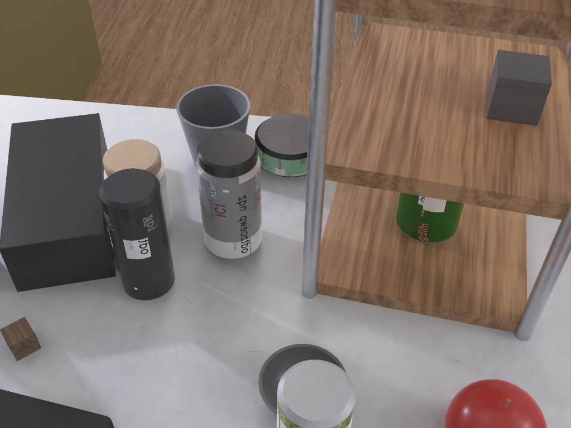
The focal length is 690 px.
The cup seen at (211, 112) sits 82.1 centimeters from the camera.
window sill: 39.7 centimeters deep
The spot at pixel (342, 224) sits 73.1 centimeters from the camera.
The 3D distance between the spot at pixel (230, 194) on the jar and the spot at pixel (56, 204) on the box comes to 18.1 centimeters.
